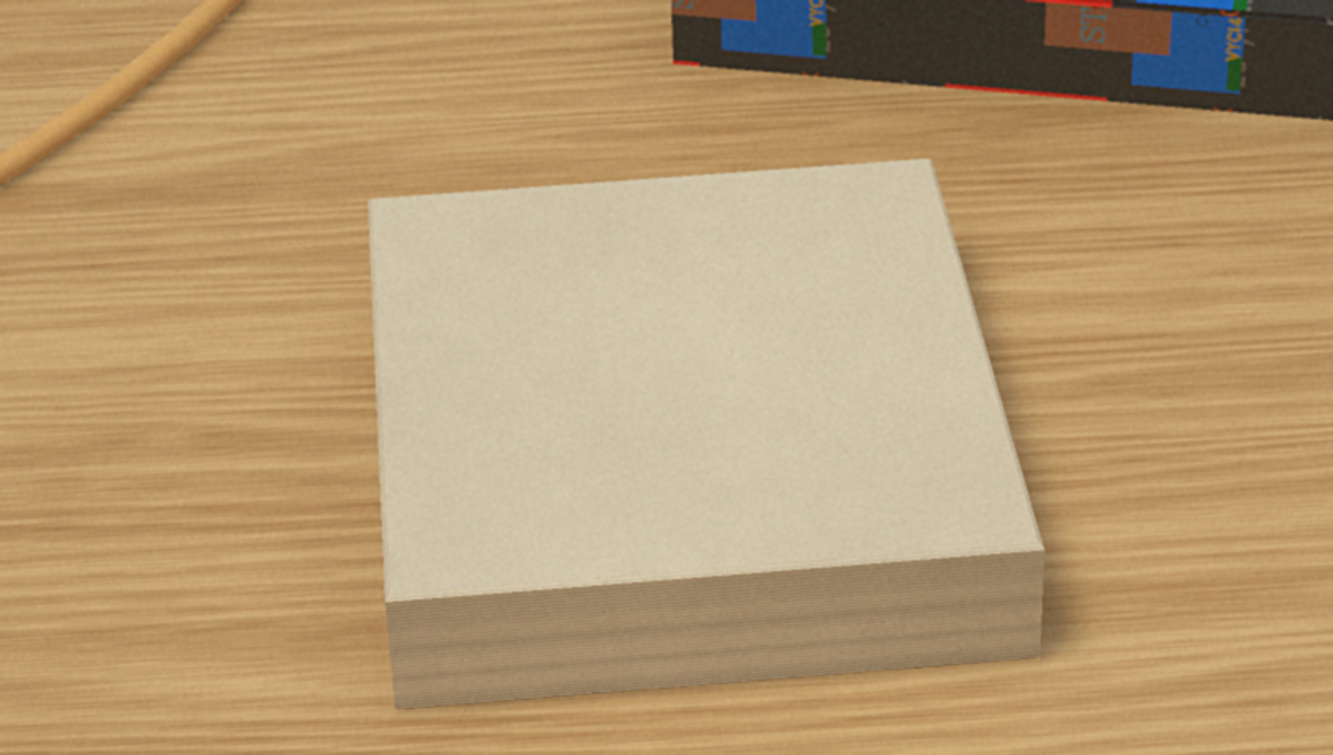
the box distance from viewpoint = 0.549 meters.
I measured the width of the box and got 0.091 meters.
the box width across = 0.091 meters.
